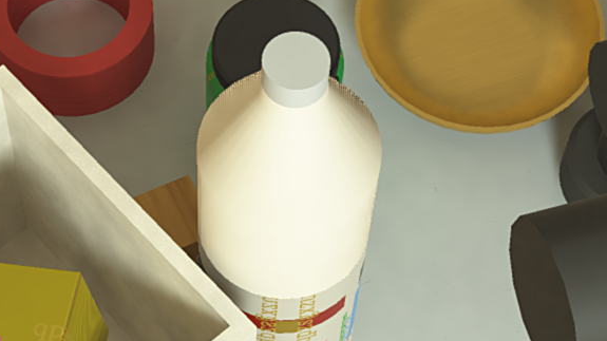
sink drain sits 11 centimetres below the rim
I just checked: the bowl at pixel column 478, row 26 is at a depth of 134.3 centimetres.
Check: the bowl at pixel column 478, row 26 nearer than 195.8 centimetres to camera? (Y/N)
Y
